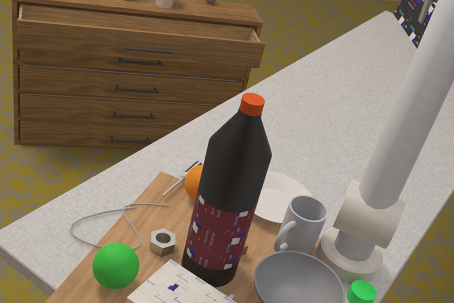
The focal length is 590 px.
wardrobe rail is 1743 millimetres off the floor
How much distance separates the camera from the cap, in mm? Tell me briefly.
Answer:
The cap sits 925 millimetres from the camera.
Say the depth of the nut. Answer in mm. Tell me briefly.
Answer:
The distance between the lens and the nut is 915 millimetres.
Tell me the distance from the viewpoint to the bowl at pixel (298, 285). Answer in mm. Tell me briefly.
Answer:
Along the camera's viewing axis, the bowl at pixel (298, 285) is 935 millimetres out.
